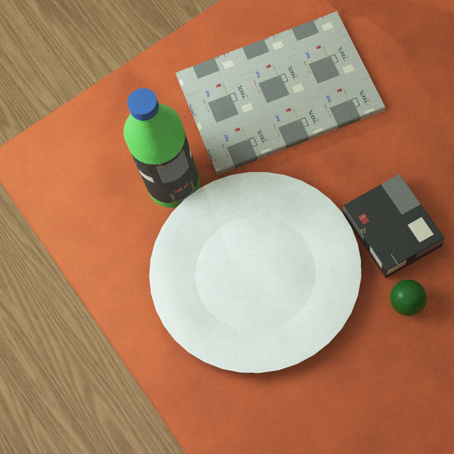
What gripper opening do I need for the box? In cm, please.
~7.8 centimetres.
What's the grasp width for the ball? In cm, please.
~3.9 centimetres.
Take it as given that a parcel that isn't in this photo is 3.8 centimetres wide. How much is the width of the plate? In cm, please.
~23.7 centimetres.
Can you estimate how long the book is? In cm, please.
~21.5 centimetres.
